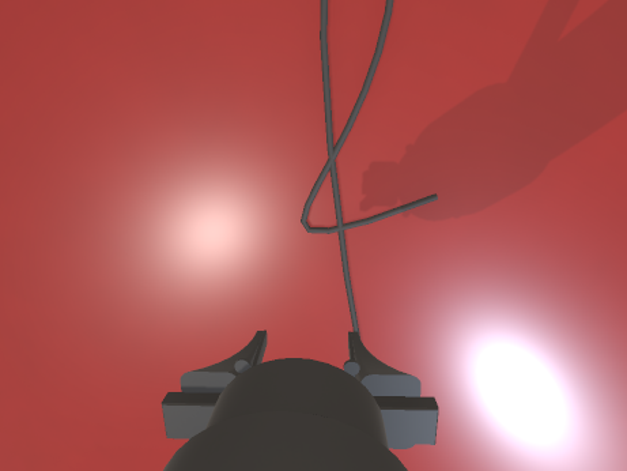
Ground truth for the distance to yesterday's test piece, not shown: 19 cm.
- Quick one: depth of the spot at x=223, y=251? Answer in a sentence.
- The z-distance from the camera to the spot at x=223, y=251 is 28.3 cm.
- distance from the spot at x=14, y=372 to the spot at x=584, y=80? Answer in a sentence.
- Taking depth into account, the spot at x=14, y=372 and the spot at x=584, y=80 are 51.7 cm apart.
